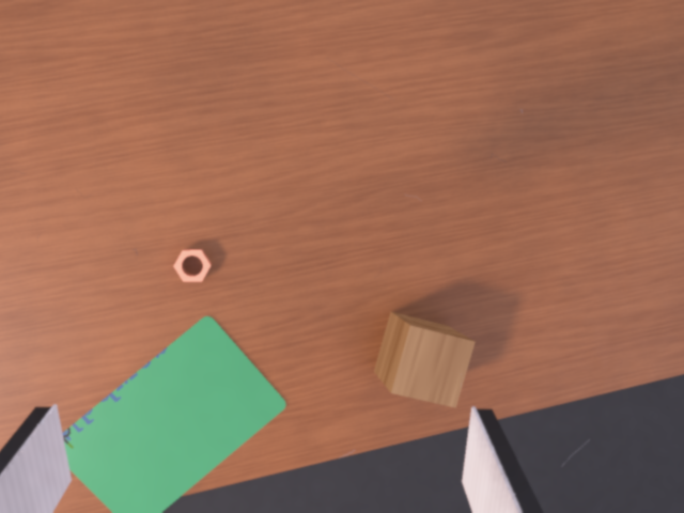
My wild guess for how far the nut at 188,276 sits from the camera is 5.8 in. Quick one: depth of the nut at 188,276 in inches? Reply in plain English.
Depth: 8.4 in.
